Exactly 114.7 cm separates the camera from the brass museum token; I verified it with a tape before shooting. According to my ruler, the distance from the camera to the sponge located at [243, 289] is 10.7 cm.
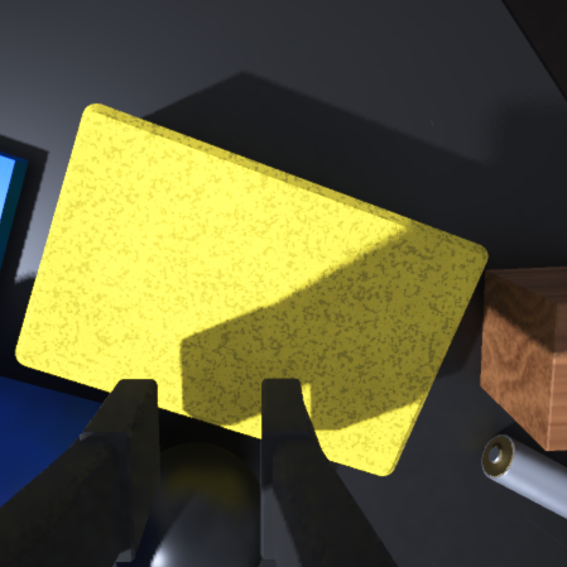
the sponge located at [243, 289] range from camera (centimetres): 10.7
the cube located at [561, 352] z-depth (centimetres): 11.6
